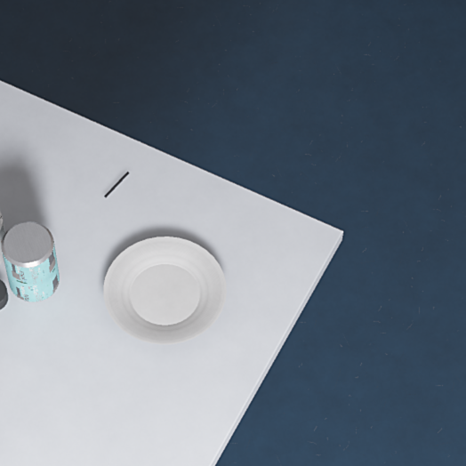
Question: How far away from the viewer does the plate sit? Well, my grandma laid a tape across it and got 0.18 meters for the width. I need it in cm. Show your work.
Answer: Actual size ≈ 18.0 cm (from the question)
Edge pixels: (103, 290), (226, 290)
Size in the image = 226 - 103 = 123 px
Focal length ≈ 1510 px
Distance = focal length × actual size / size in the image = 1510 × 18.0 / 123 = 221.0 cm
